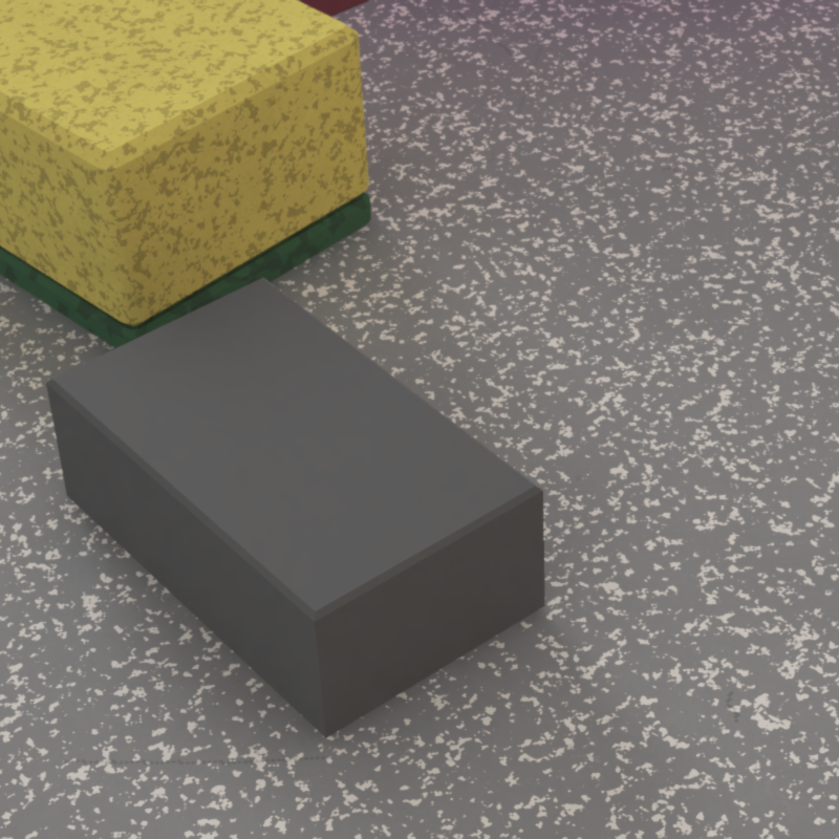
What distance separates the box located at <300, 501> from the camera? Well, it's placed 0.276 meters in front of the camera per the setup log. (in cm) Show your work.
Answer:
Depth = 27.6 cm (as stated)
No estimate is needed, so the answer is 27.6 cm.
